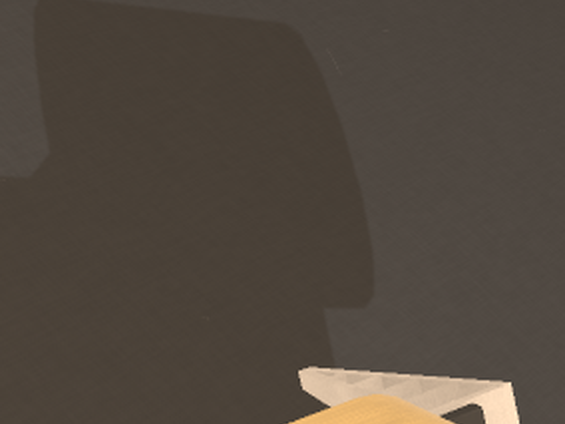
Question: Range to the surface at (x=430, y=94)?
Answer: 91.9 centimetres, roughly.

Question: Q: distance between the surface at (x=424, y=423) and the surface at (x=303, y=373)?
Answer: Estimated: 12.3 centimetres.

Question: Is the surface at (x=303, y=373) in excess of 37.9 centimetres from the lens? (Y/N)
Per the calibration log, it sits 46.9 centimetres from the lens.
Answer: Y.

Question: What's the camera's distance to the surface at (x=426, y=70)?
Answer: That's 93.8 centimetres.

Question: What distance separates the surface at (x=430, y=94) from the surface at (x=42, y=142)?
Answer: 28 centimetres

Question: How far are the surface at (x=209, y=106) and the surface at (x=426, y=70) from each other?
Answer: It comes to 18 centimetres.

